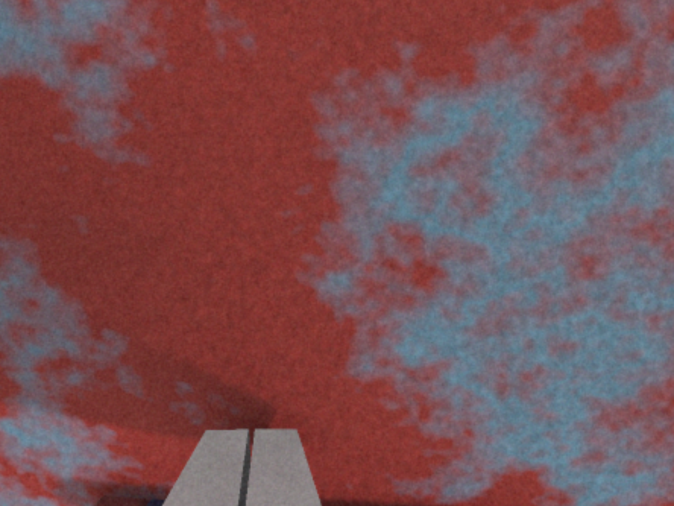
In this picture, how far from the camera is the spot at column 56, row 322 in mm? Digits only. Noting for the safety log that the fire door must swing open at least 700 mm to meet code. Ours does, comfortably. 119
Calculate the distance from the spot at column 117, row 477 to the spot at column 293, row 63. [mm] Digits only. 84
